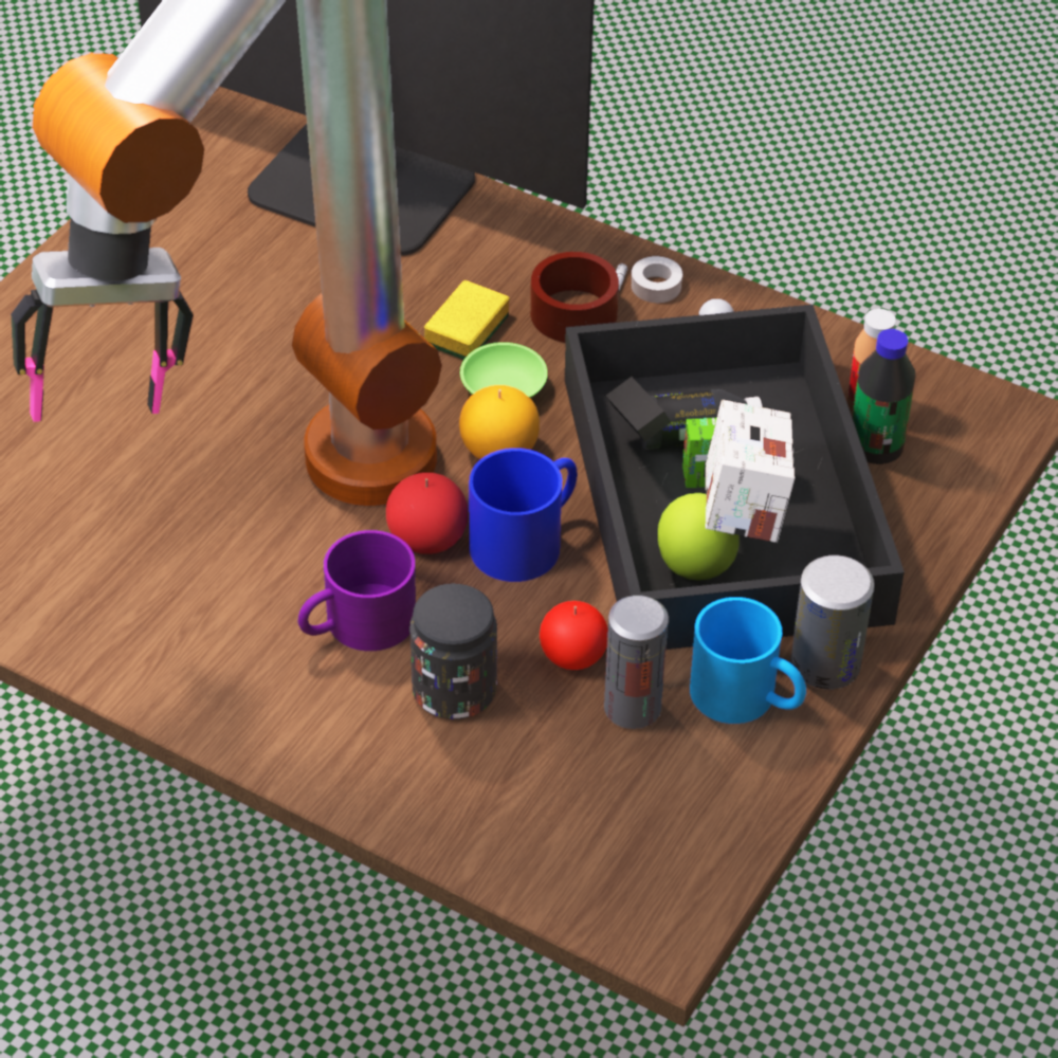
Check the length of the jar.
0.4 feet
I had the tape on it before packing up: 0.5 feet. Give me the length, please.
0.5 feet
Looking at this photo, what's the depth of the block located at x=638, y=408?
10.2 feet
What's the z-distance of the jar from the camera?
9.2 feet
